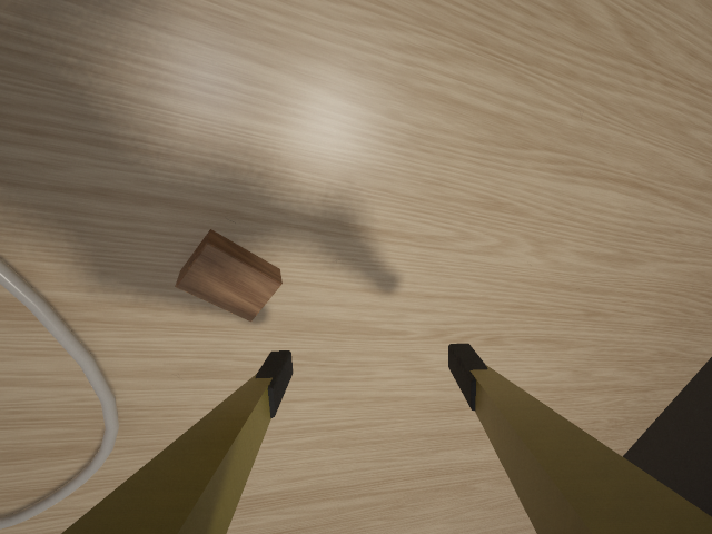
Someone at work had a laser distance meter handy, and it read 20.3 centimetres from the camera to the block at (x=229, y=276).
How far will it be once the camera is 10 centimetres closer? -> 10.3 centimetres
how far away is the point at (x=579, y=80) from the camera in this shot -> 22.6 centimetres
